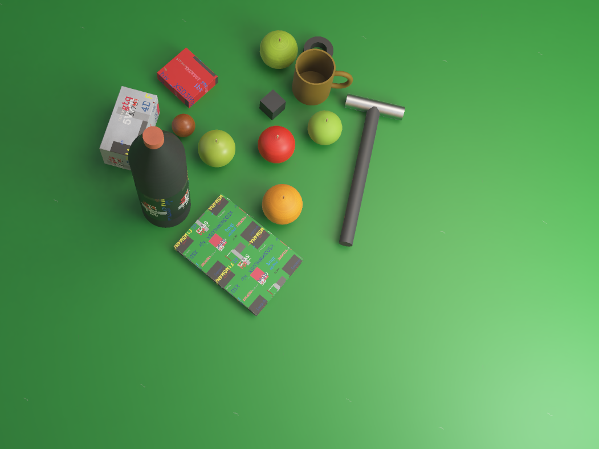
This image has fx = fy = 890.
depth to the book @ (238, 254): 156 cm
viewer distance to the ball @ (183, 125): 159 cm
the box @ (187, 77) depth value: 164 cm
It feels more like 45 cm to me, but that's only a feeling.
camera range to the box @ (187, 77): 164 cm
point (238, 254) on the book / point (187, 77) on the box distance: 35 cm
